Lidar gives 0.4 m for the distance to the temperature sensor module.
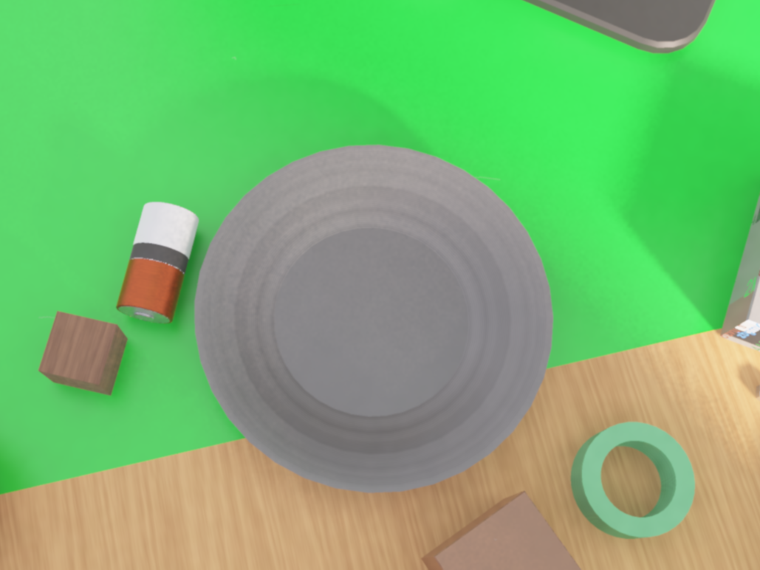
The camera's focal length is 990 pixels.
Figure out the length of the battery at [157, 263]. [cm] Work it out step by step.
Depth ≈ 44.5 cm
Endpoints: (142, 320), (173, 205)
Size in the image = sqrt((173 - 142)^2 + (320 - 205)^2) = 119 px
Physical size = depth * size in the image / focal length = 44.5 * 119 / 990 = 5.3 cm
